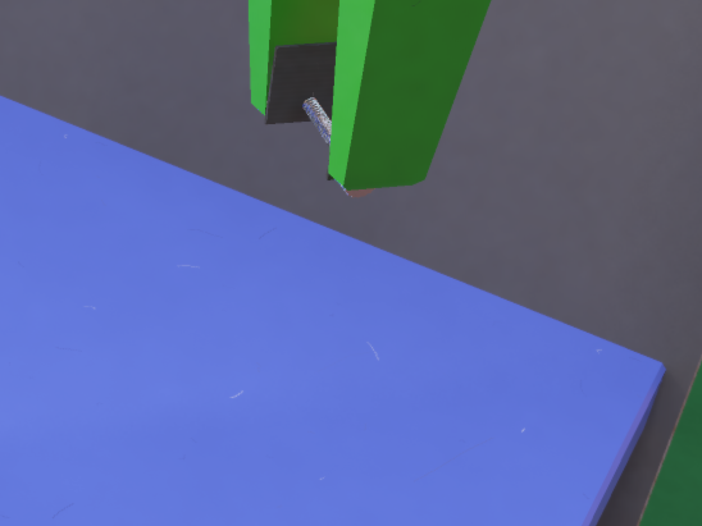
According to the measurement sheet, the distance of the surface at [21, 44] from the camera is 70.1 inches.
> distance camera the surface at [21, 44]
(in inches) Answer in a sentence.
Measured from the camera, the surface at [21, 44] is 70.1 inches away.
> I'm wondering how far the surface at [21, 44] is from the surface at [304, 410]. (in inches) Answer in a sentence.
The surface at [304, 410] and the surface at [21, 44] are 9.8 inches apart.
